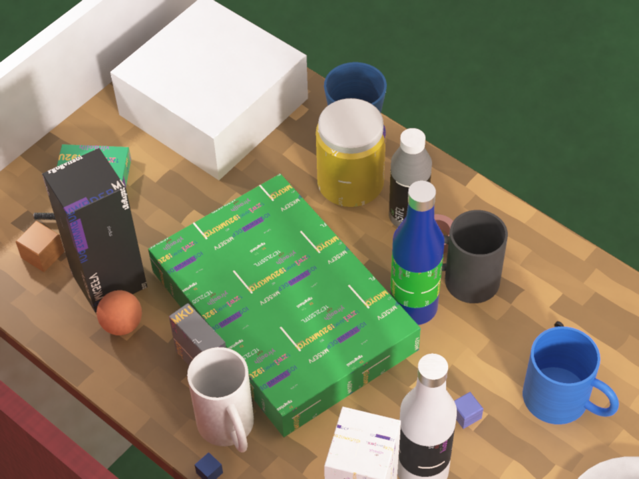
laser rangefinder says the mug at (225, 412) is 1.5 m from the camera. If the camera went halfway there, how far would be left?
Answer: 0.75 m
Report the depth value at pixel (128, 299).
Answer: 1.63 m
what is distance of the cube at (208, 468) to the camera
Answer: 1.53 m
